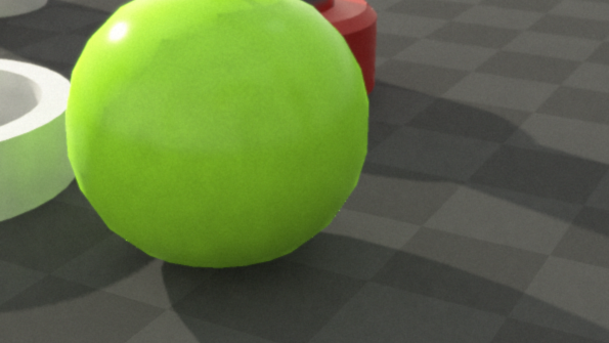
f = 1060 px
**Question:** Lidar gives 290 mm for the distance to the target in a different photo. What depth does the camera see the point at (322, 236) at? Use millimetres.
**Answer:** 298 mm, roughly.

